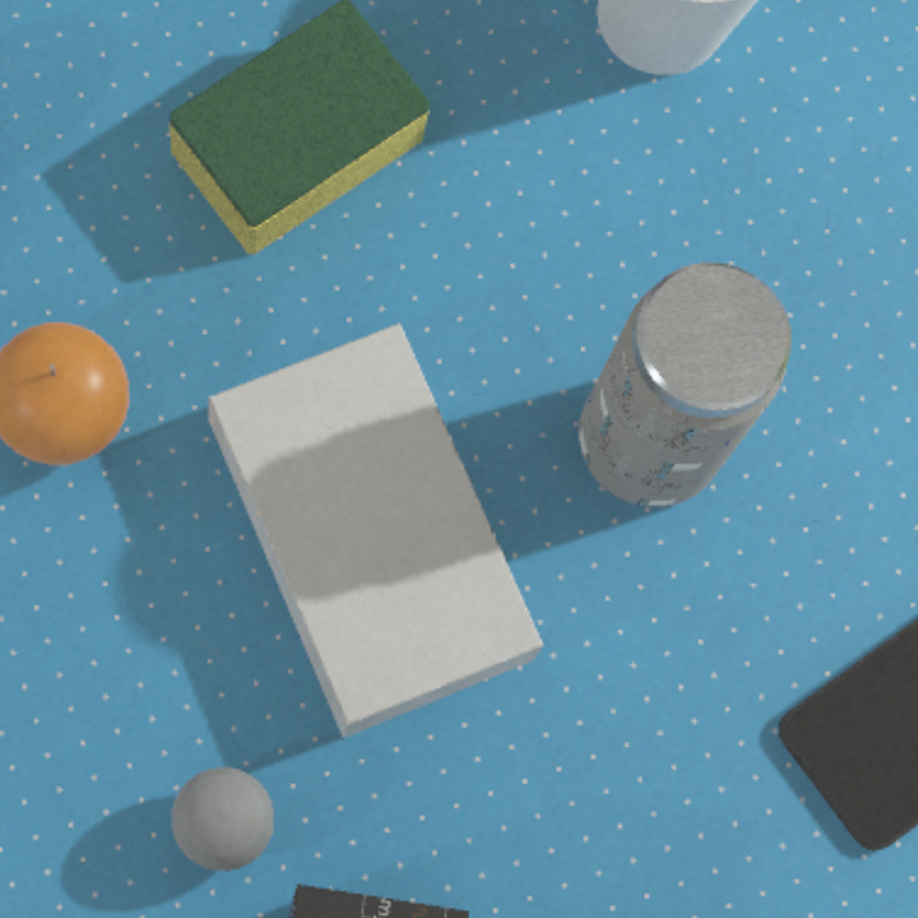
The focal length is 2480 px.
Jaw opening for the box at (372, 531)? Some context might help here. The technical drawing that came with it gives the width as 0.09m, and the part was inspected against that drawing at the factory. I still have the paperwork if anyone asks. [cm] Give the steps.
Real size = 9.0 cm (your figure)
There's nothing to calculate: the width is 9.0 cm.
